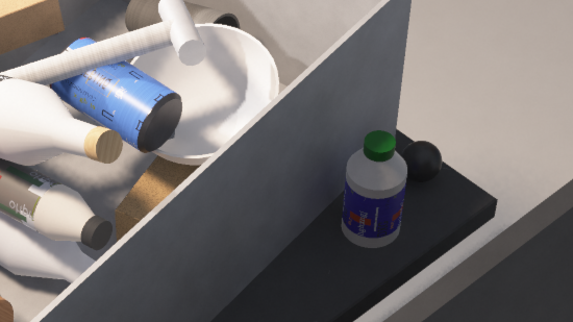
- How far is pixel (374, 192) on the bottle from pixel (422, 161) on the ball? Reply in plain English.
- Straight-line distance, pixel (374, 192) on the bottle to pixel (422, 161) on the ball: 11 cm.
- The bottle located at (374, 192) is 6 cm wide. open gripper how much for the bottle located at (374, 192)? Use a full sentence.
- The width across the bottle located at (374, 192) works out to 6 cm.
